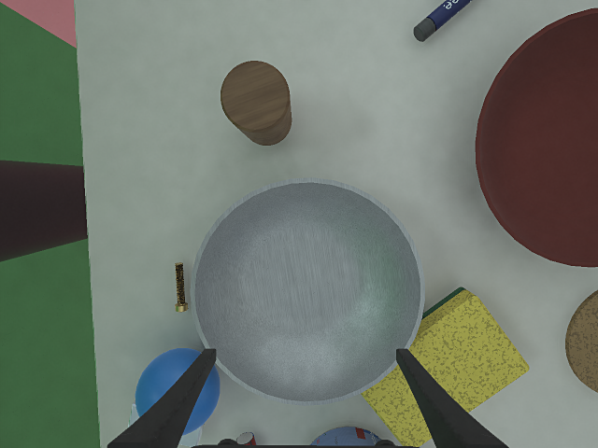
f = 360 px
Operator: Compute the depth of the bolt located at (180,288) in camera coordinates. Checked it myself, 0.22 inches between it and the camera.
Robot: About 10.6 inches, going by the photo. Is 0.22 inches a typo?
